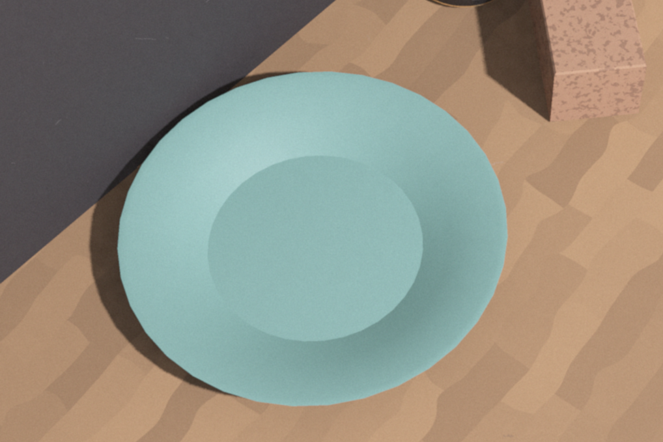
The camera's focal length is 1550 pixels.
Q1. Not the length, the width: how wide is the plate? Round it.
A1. It's about 17cm across.

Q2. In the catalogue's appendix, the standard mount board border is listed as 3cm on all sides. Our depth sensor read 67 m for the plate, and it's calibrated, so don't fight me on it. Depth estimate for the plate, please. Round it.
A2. I think there's been a mix-up: it looks like 67cm, not 67 m.

